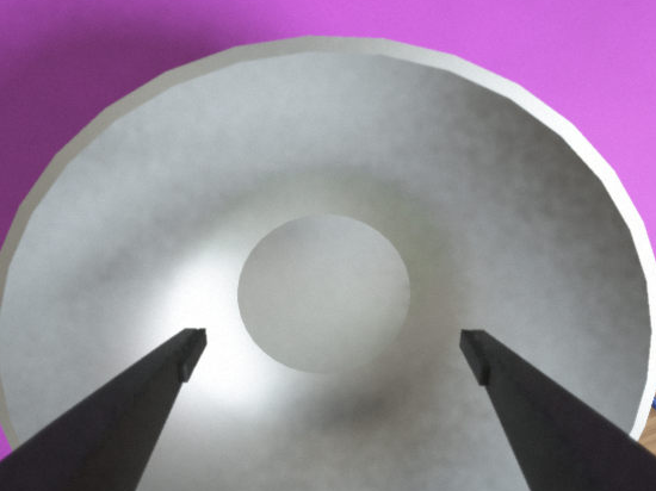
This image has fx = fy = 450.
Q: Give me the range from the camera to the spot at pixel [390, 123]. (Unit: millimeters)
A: 134 mm.
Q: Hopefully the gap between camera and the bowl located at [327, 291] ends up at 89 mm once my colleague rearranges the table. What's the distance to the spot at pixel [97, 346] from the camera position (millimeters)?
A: 144 mm.
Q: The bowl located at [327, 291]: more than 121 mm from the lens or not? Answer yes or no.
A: Yes.
